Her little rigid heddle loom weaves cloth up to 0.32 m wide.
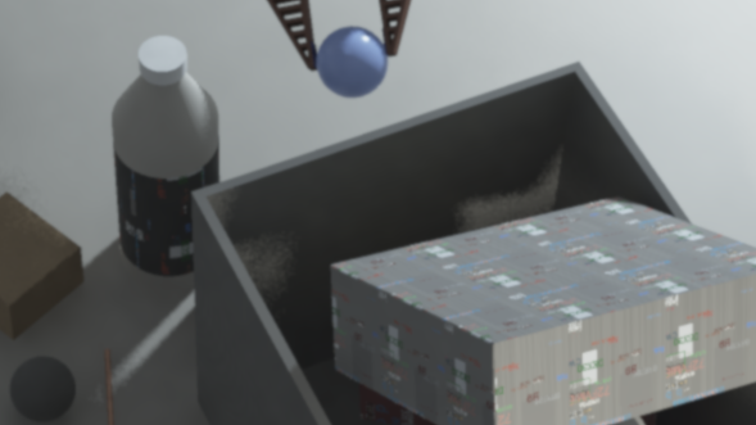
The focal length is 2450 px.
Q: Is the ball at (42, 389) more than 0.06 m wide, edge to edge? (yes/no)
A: no
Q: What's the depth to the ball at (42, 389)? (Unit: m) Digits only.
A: 1.57
